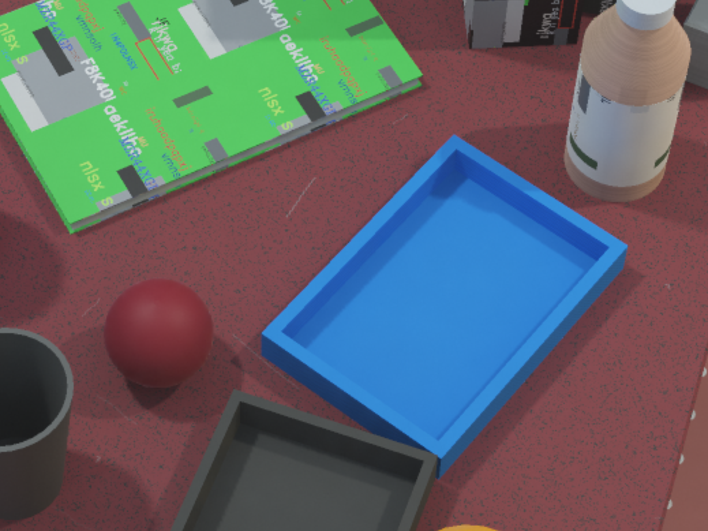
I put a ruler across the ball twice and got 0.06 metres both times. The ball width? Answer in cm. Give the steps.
True size = 6.0 cm (given)
There's nothing to calculate: the width is 6.0 cm.
